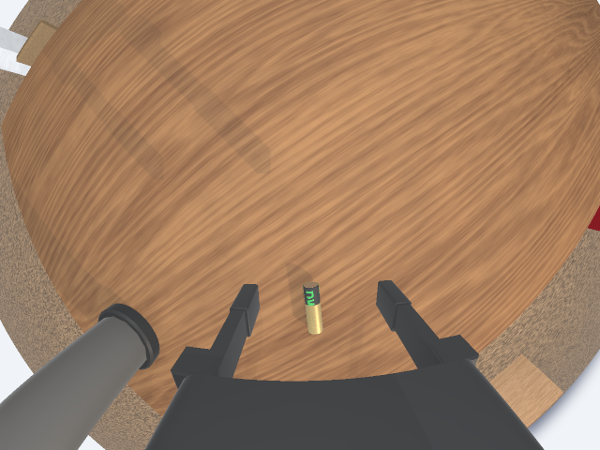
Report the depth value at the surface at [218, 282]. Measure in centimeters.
22.8 cm.
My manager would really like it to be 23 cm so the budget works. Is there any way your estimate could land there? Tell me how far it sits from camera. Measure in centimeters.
22.8 cm.
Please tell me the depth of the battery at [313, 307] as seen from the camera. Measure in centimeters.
21.5 cm.
